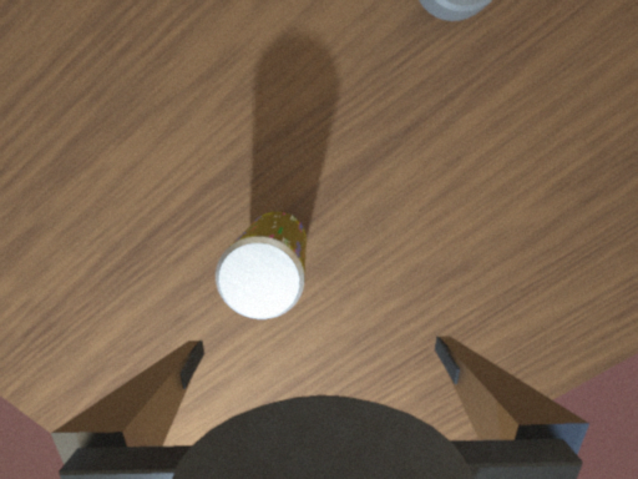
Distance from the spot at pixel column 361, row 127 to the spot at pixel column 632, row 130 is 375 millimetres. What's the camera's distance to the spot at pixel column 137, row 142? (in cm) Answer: Approximately 36.5 cm
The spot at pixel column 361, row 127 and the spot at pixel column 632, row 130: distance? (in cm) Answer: 37.5 cm
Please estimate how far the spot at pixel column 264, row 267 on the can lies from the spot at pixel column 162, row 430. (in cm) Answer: Approximately 15.6 cm
